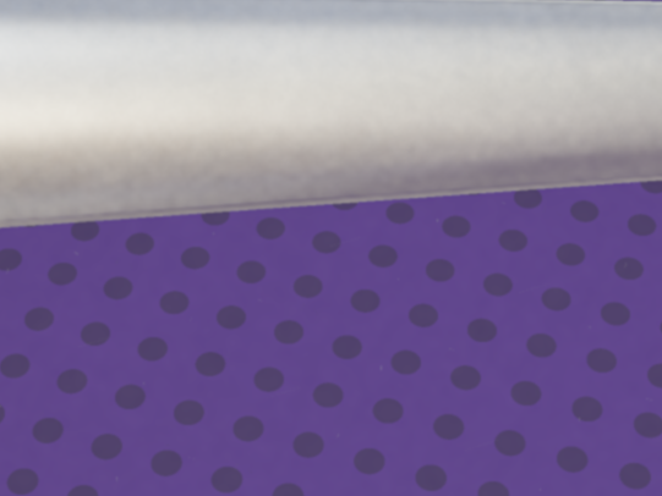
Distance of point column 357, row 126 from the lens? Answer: approximately 453 millimeters
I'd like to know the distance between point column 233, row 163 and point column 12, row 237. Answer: approximately 1404 millimeters
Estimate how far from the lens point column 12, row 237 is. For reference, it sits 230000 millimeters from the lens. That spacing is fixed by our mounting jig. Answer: It looks closer to 1813 millimeters, so I'd double-check that 230000 millimeters.
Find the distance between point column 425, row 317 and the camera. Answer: approximately 1756 millimeters
